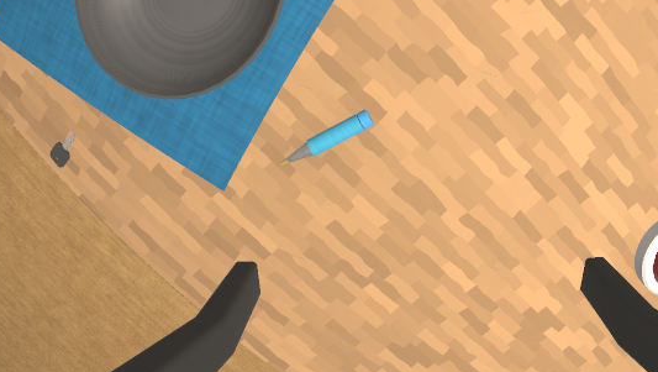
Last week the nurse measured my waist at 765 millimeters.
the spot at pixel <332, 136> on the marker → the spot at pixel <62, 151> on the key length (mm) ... 296
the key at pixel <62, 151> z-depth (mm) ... 460
